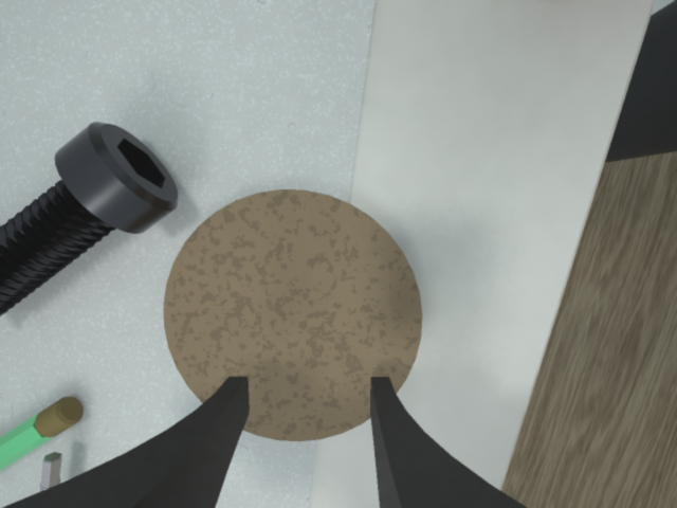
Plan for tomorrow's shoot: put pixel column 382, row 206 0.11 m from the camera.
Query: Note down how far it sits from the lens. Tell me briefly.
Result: About 0.126 m from the camera.
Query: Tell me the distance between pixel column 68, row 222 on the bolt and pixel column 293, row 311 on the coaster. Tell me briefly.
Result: Straight line: 0.07 m.
